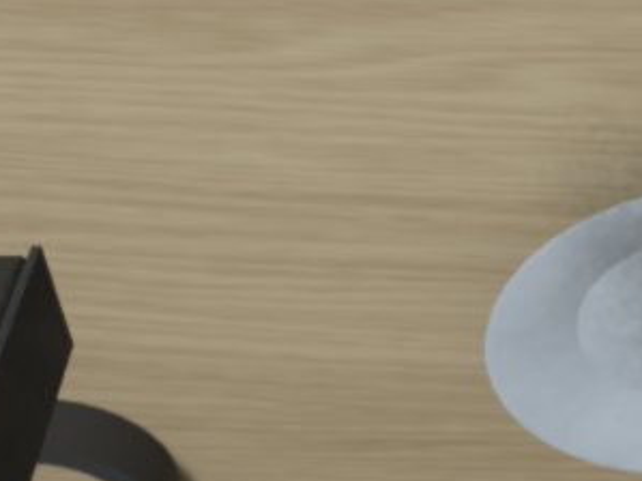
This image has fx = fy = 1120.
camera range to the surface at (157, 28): 34.3 cm
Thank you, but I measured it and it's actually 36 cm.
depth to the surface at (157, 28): 36 cm
